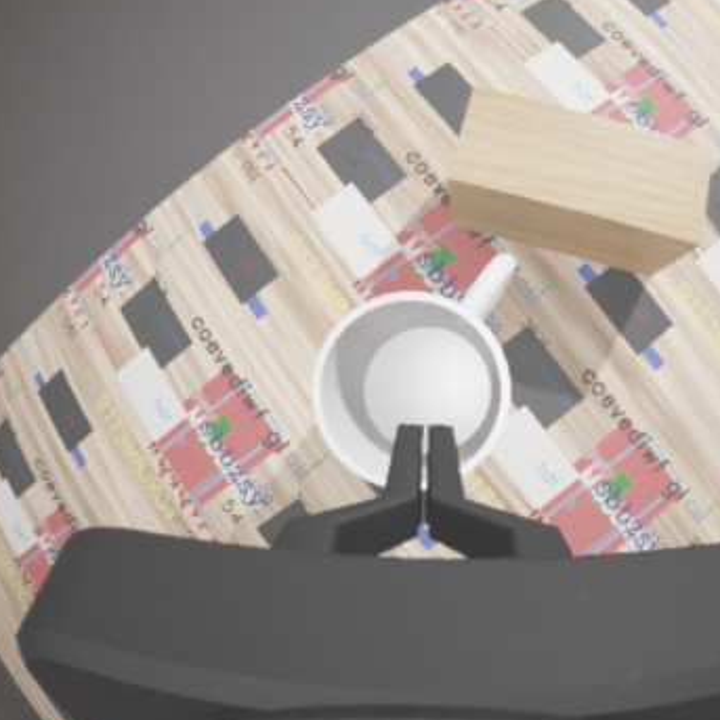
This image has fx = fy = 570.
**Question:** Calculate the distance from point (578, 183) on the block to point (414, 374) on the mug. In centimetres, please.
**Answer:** 14

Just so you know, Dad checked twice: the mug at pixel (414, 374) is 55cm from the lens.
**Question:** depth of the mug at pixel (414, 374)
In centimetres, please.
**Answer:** 55

